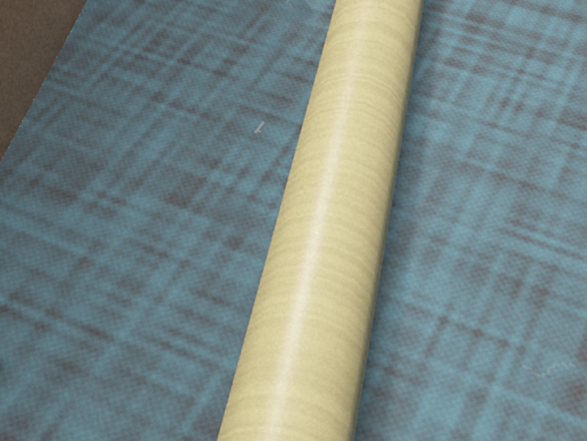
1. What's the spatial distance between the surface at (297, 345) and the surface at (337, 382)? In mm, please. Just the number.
10
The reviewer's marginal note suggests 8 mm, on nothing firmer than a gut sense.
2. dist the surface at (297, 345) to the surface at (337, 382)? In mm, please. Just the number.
10
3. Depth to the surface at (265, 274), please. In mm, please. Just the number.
197
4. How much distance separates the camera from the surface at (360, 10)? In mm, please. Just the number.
251
